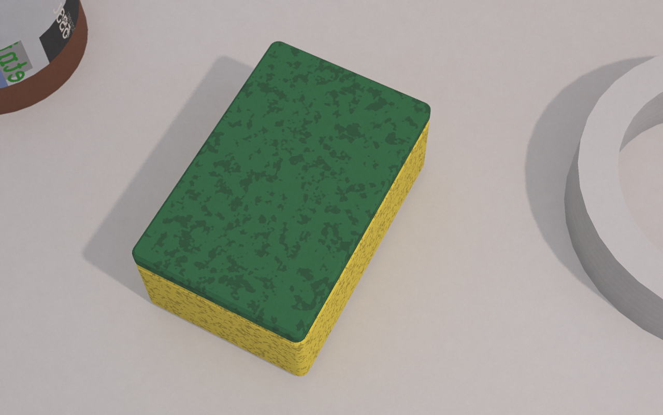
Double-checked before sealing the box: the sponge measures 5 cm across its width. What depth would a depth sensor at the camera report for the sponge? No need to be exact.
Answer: 25 cm.
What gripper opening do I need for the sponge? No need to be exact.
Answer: 5 cm.
